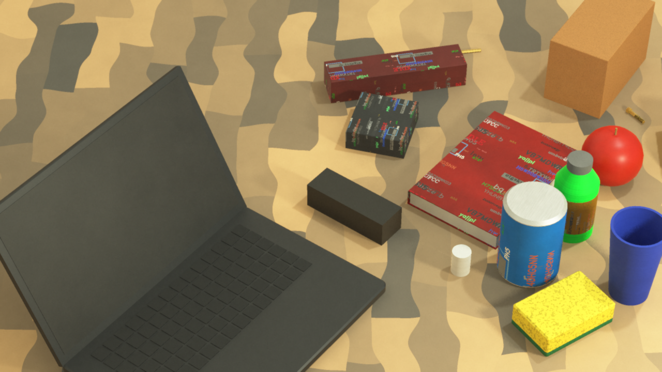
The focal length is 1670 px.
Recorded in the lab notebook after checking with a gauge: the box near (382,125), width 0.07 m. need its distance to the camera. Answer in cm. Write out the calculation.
Real span = 7.0 cm (given)
Opposite edges: (351, 119), (413, 130)
Apparent span = √((413 - 351)² + (130 - 119)²) = 63 px
Depth = focal length × real span / apparent span = 1670 × 7.0 / 63 = 185.6 cm
